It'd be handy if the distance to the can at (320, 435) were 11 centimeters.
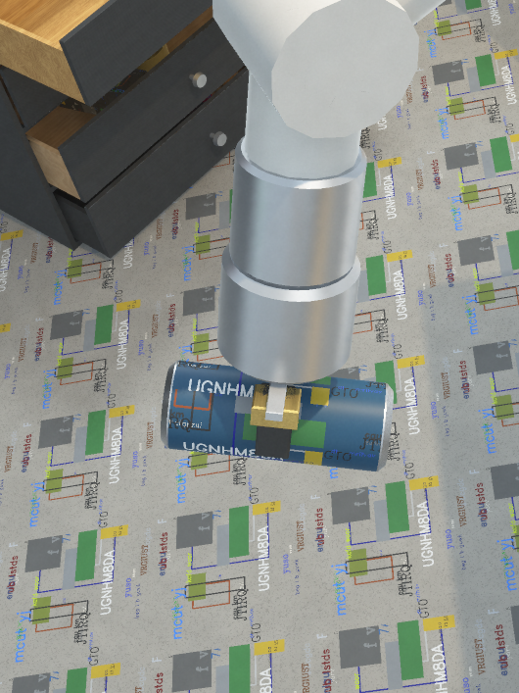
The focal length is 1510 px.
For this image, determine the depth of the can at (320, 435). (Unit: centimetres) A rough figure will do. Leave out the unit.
88
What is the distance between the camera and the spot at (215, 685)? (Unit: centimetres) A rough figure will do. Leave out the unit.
212
